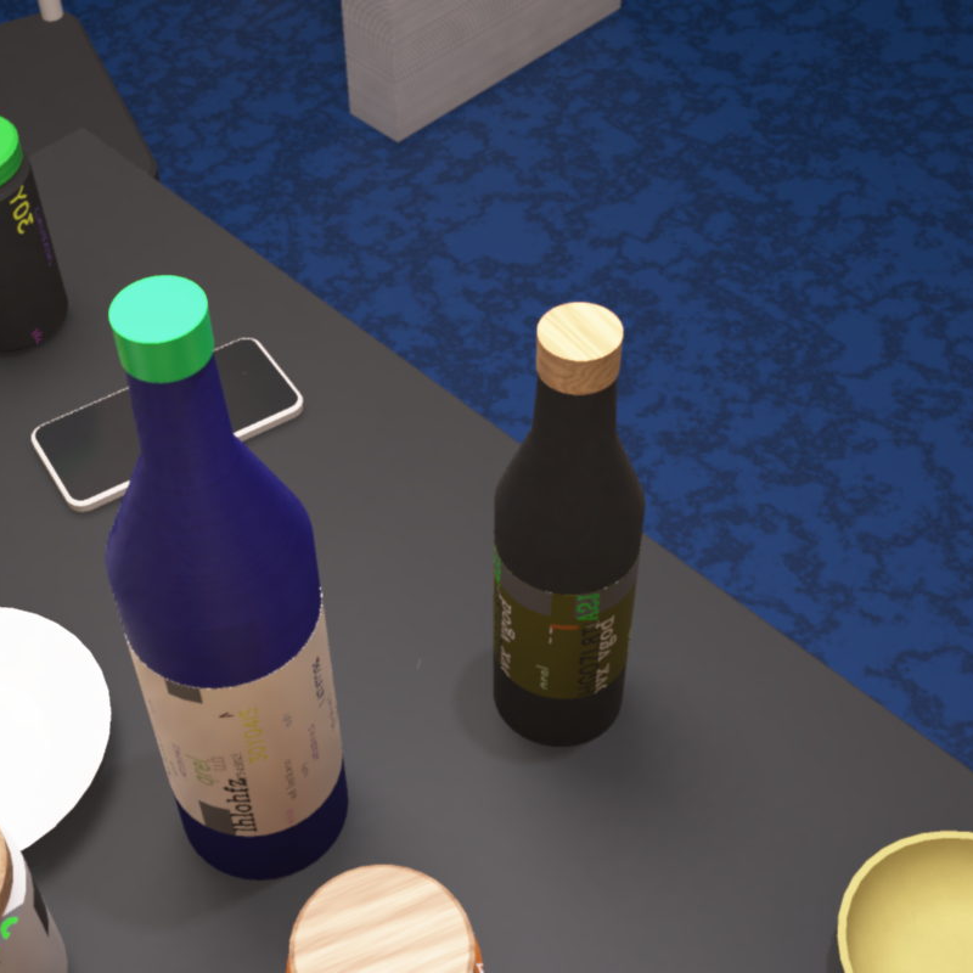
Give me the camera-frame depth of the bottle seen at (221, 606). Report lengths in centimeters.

52.5 cm.

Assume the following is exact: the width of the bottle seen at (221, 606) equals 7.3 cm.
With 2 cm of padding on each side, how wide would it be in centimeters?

11.3 cm.

